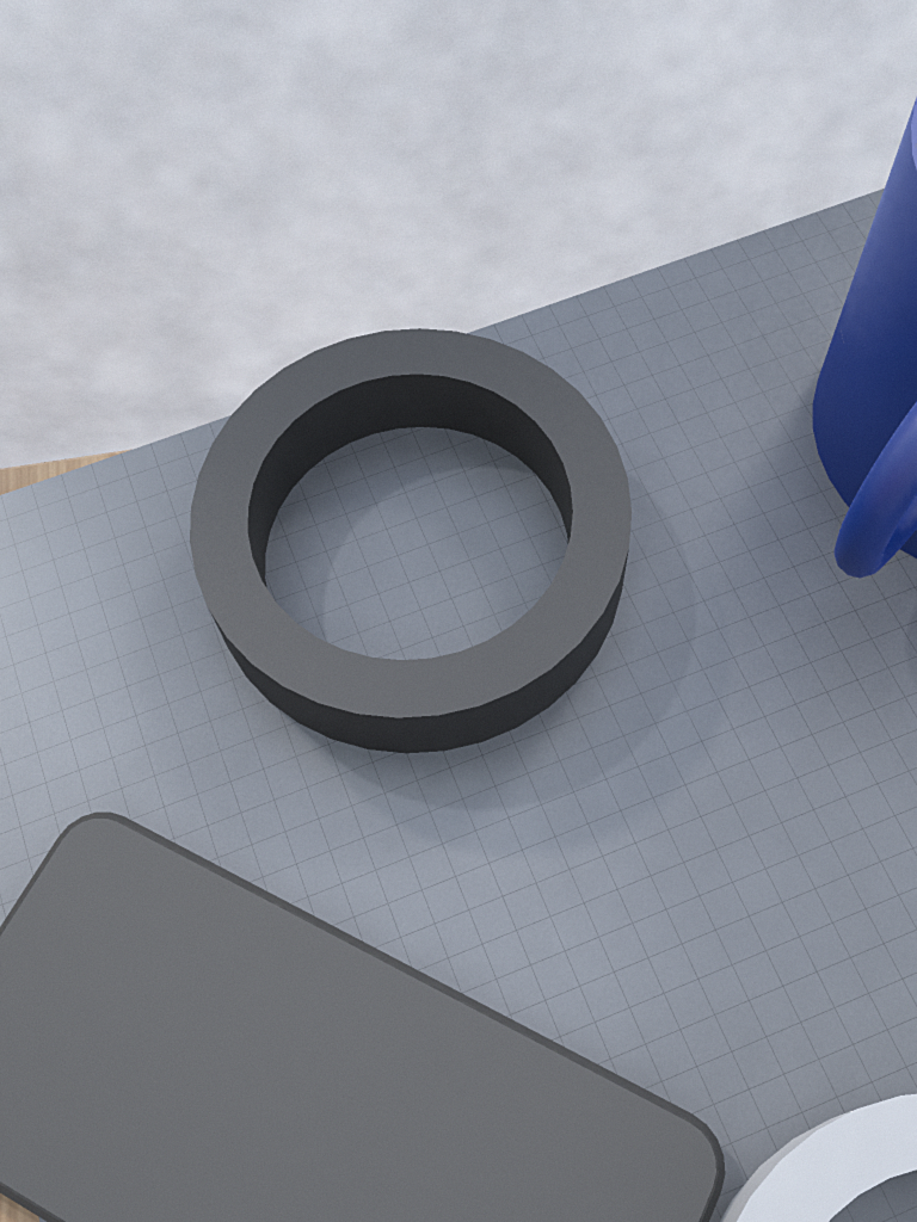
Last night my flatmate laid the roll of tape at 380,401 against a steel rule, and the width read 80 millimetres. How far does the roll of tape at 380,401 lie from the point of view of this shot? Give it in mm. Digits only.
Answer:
268
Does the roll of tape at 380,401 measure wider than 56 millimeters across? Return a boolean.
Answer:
True
